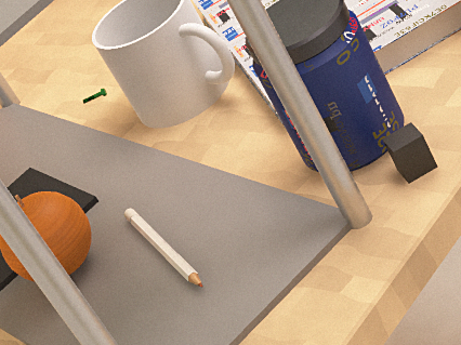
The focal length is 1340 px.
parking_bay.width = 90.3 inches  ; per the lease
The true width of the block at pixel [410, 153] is 0.9 inches.
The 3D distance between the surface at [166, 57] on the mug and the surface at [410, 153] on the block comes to 9.8 inches.
